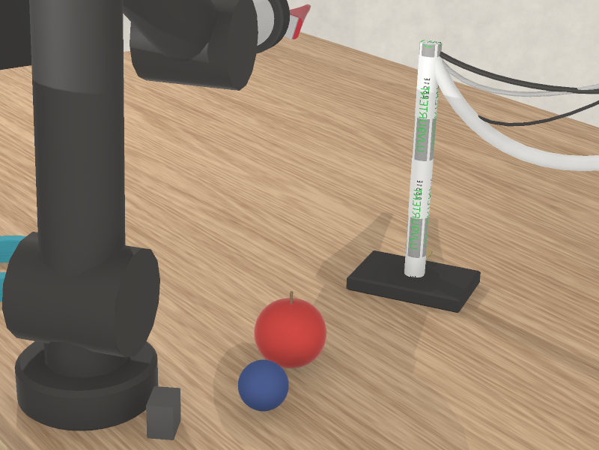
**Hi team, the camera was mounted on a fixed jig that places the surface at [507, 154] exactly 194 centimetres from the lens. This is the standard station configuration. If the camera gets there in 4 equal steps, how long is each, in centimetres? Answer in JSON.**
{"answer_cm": 48.5}

